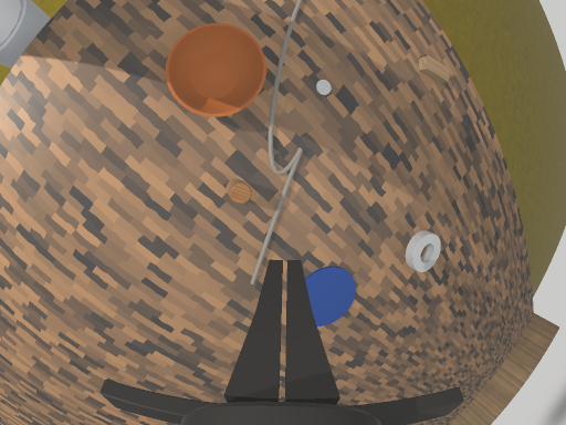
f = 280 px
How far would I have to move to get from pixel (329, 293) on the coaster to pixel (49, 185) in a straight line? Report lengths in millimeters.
About 376 millimeters.
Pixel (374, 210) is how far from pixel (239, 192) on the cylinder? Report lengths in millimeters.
About 192 millimeters.
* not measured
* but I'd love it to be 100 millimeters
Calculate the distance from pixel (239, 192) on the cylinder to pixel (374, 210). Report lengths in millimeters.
About 192 millimeters.
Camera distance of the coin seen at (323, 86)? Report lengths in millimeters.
About 296 millimeters.
